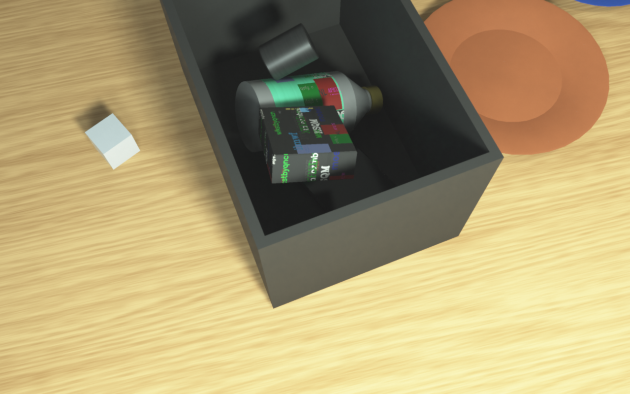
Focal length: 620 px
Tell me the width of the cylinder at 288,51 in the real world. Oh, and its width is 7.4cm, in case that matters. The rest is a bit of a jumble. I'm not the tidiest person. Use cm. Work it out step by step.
True size: about 7.4 cm, as given
So the width is 7.4 cm.
